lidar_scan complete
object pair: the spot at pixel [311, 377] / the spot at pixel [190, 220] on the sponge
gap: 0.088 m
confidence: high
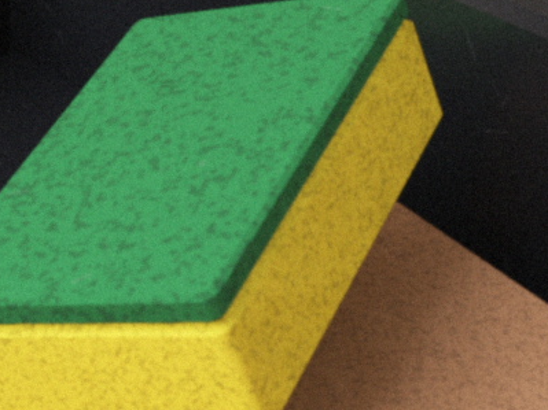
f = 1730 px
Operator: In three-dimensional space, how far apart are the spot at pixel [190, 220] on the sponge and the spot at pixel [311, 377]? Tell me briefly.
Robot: It's 0.088 m, as stated.
